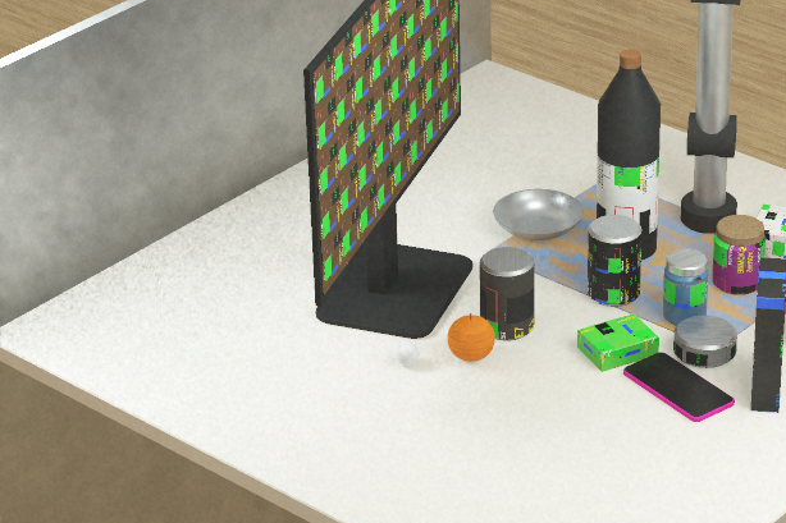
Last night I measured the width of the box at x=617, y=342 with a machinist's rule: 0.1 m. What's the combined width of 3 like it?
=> 0.3 m
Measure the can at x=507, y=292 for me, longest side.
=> 0.13 m
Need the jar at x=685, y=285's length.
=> 0.1 m
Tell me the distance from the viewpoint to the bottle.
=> 3.71 m
